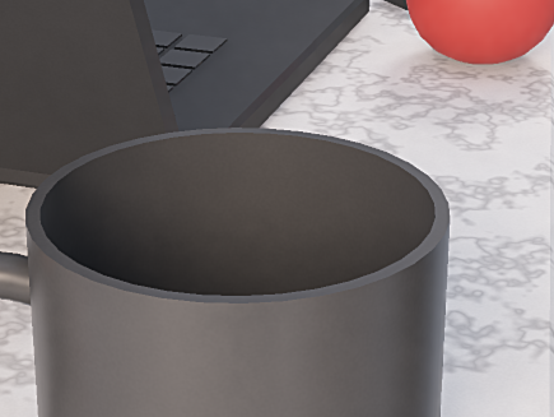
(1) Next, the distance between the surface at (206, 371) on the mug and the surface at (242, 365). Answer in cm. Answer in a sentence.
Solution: The distance from the surface at (206, 371) on the mug to the surface at (242, 365) is 0.7 cm.
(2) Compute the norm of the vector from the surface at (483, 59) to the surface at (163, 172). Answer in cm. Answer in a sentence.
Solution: Measured point to point, the surface at (483, 59) and the surface at (163, 172) are 30.9 cm apart.
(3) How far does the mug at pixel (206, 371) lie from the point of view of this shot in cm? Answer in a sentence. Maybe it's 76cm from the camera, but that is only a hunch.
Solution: The depth at the mug at pixel (206, 371) is 32.7 cm.
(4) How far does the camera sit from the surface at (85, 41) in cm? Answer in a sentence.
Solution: The z-distance from the camera to the surface at (85, 41) is 51.9 cm.
